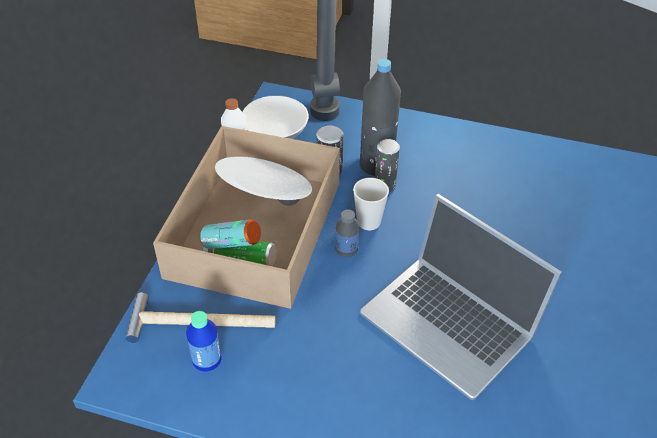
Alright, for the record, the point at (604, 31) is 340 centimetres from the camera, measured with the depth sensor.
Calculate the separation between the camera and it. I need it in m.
Depth: 3.4 metres.
